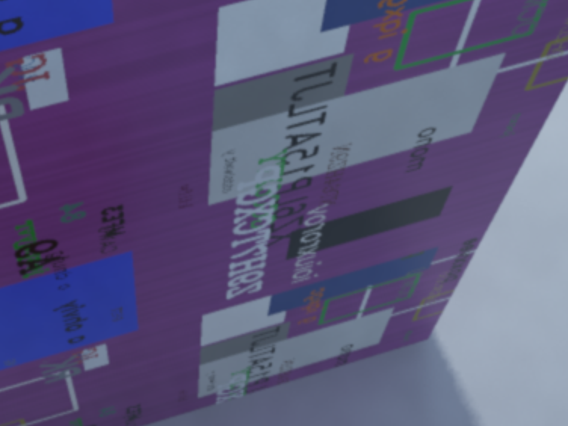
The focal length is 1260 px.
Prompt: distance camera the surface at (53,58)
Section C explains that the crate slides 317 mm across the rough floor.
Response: It's roughly 210 mm from the lens.

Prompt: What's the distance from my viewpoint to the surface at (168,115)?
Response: About 241 mm from the camera.

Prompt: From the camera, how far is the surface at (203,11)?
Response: 213 mm or so.

